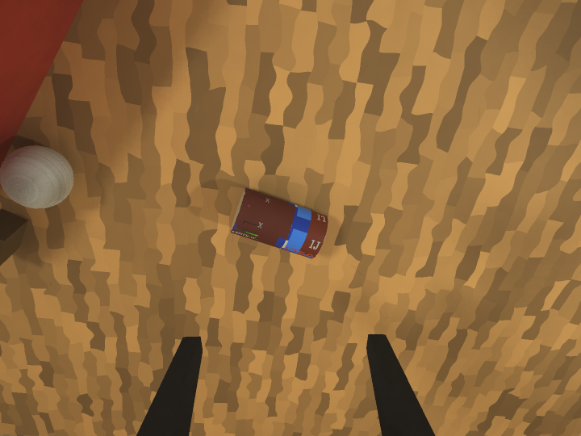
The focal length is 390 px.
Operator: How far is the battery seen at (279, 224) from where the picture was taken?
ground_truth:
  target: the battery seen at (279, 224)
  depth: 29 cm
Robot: The stated value is 29 cm.
